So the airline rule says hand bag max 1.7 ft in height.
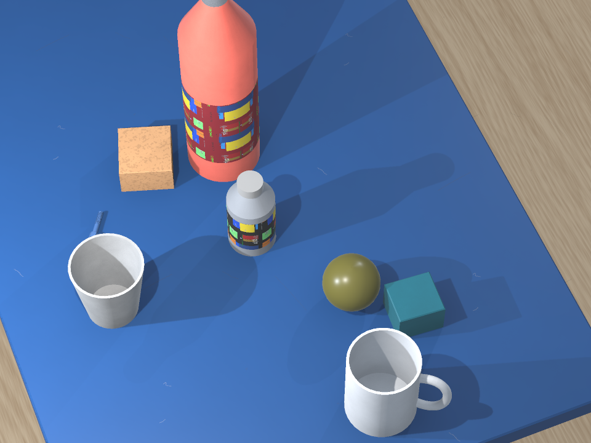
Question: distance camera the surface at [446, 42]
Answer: Roughly 10.9 ft

